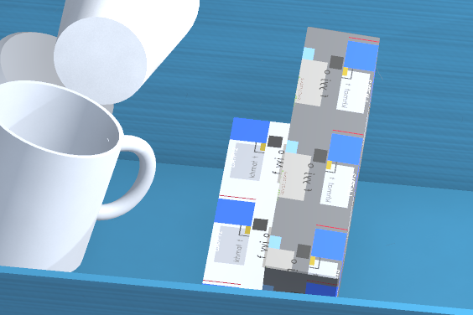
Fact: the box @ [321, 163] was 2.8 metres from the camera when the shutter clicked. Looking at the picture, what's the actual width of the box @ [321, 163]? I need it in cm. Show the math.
Depth ≈ 280.0 cm (as stated)
Endpoints: (284, 157), (359, 170)
Apparent size = √((359 - 284)² + (170 - 157)²) = 76 px
Focal length ≈ 5040 px
Actual size = depth × apparent size / focal length = 280.0 × 76 / 5040 = 4.2 cm
